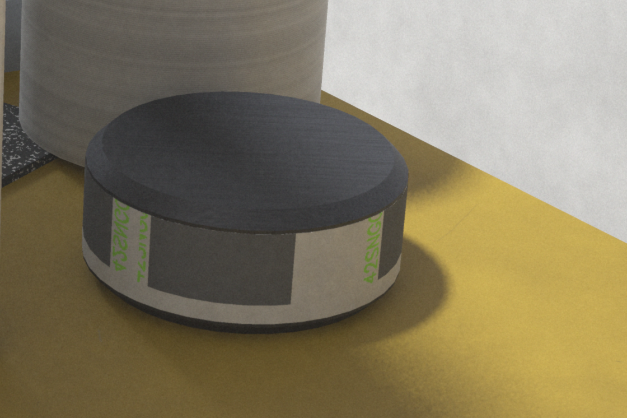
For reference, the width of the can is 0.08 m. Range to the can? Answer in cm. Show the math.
Physical size = 8.0 cm (from the question)
Opposite edges: (83, 206), (404, 219)
Size in the image = √((404 - 83)² + (219 - 206)²) = 321 px
Focal length ≈ 2530 px
Distance = focal length · physical size / size in the image = 2530 · 8.0 / 321 = 63.1 cm
